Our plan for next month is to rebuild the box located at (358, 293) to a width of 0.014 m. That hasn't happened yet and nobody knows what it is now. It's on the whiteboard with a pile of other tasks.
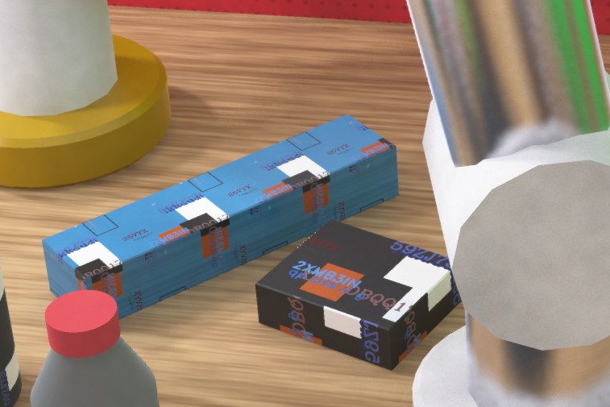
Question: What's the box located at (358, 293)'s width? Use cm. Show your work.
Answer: Depth ≈ 103.3 cm
Edges: (280, 263), (440, 321)
Apparent size = √((440 − 280)² + (321 − 263)²) = 170 px
Focal length ≈ 1970 px
True size = depth × apparent size ÷ focal length = 103.3 × 170 ÷ 1970 = 8.9 cm
